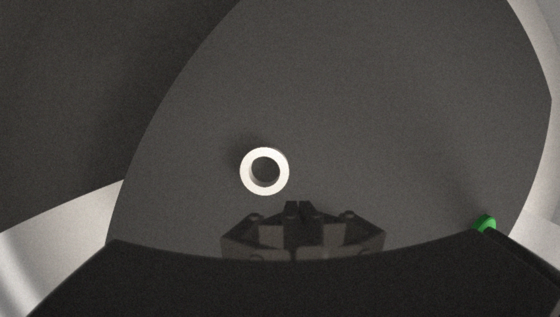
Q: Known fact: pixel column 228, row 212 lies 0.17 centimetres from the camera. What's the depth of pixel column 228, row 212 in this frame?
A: 0.17 centimetres can't be right. It looks like about 22.9 centimetres.
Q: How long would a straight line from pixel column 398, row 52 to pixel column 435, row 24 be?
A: 10.1 centimetres or so.
